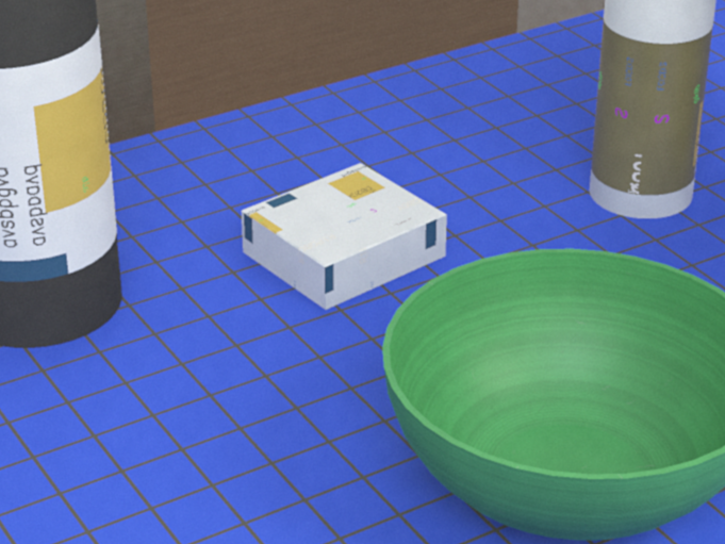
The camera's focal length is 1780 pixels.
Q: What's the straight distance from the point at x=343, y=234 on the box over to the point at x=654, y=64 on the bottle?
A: 190 mm
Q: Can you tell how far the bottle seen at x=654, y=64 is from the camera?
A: 953 mm
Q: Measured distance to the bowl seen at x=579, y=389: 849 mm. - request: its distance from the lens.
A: 849 mm
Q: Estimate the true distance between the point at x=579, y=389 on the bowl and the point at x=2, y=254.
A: 287 mm
